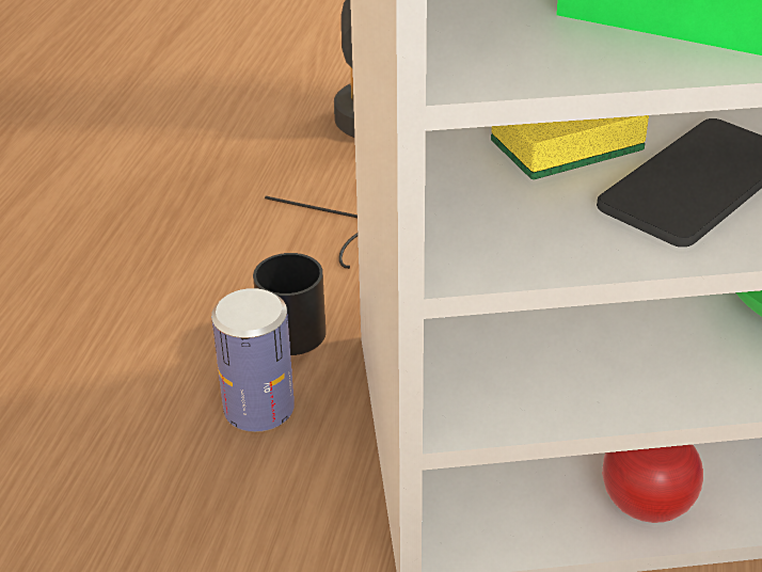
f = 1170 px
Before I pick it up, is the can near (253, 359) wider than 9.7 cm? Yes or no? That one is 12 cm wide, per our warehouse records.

Yes.

